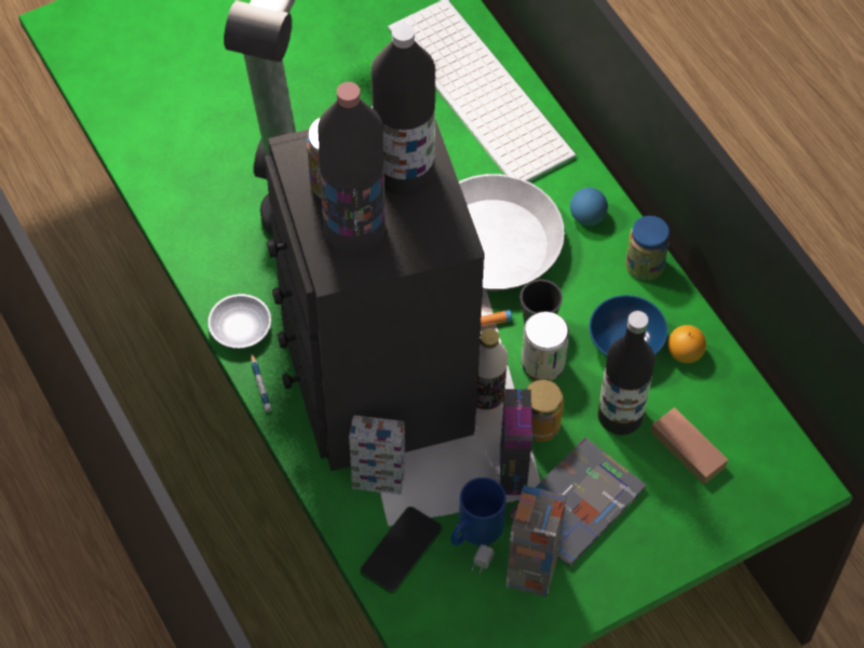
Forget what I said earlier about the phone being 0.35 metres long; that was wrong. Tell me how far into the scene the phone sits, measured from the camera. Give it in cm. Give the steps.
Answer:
Real span ≈ 14.1 cm
Endpoints: (375, 583), (426, 515)
Span in pixels = √((426 - 375)² + (583 - 515)²) = 85 px
Focal length ≈ 1950 px
Depth = focal length × real span / span in pixels = 1950 × 14.1 / 85 = 323.5 cm
